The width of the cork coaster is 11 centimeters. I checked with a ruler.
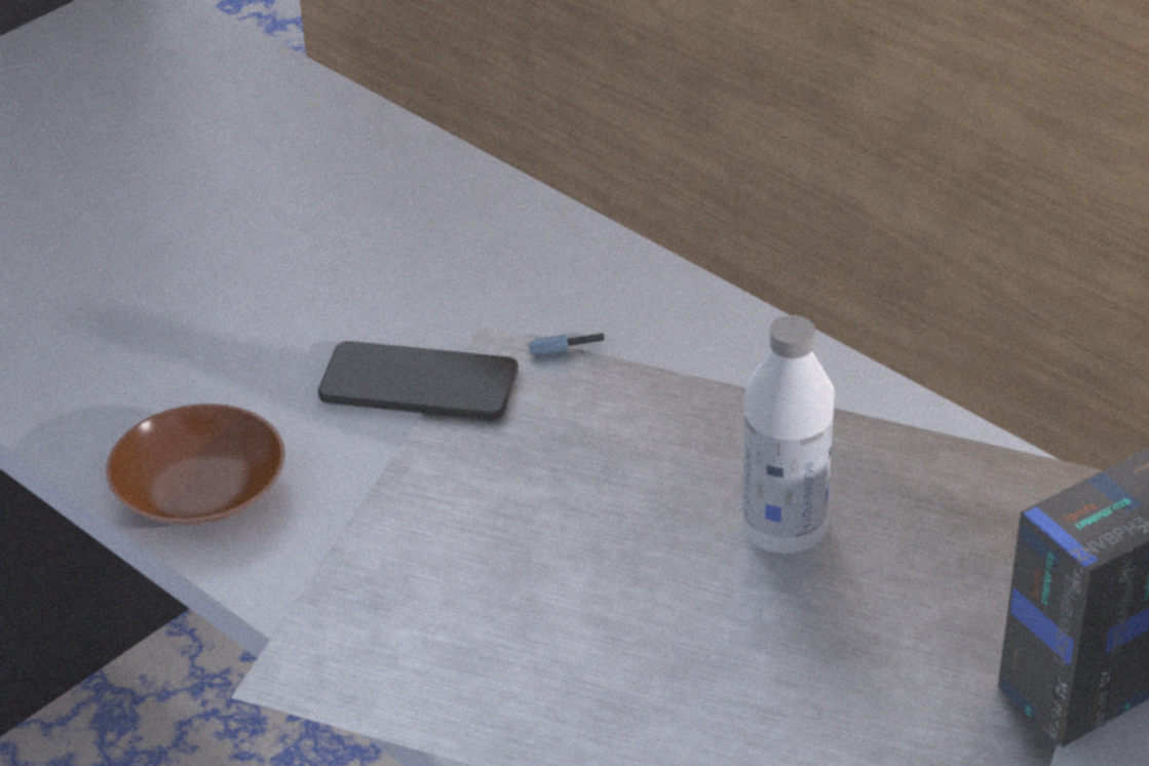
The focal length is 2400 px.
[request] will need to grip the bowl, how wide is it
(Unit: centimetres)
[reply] Something like 13 centimeters.
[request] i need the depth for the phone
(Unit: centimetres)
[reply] Approximately 182 centimeters.
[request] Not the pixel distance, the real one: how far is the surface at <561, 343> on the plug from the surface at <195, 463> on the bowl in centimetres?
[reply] Around 29 centimeters, point to point.
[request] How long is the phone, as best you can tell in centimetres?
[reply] Roughly 14 centimeters at its longest.
